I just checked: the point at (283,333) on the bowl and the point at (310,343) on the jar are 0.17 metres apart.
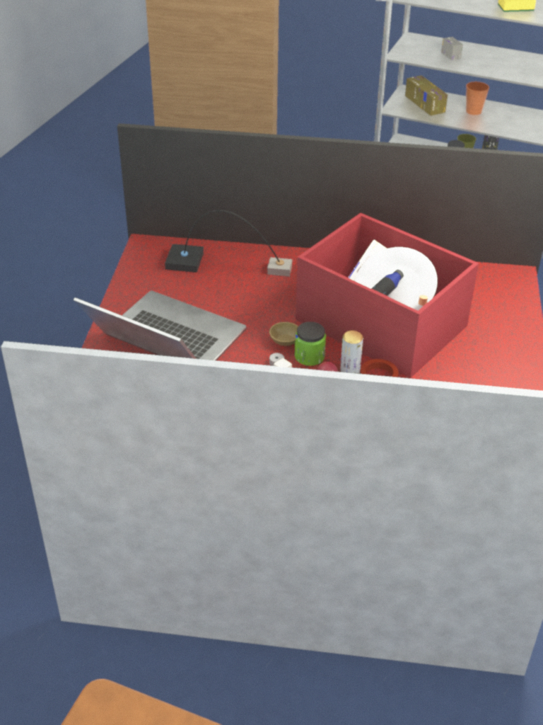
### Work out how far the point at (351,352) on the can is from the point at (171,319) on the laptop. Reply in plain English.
It comes to 0.56 metres.

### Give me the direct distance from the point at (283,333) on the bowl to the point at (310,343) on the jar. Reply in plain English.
I get 0.17 metres.

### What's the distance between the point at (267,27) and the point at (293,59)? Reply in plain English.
2.1 metres

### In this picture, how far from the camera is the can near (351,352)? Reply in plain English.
The depth is 2.58 metres.

